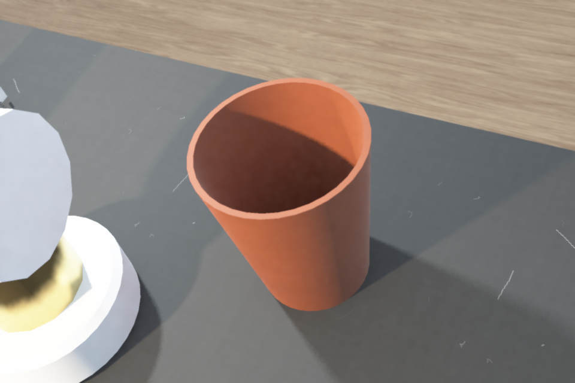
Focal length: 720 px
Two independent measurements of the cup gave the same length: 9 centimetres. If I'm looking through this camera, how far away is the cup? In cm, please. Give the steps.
True size = 9.0 cm, as given
Opposite edges: (276, 299), (280, 79)
Size in the image = √((280 - 276)² + (299 - 79)²) = 220 px
Depth = focal length × true size / size in the image = 720 × 9.0 / 220 = 29.5 cm
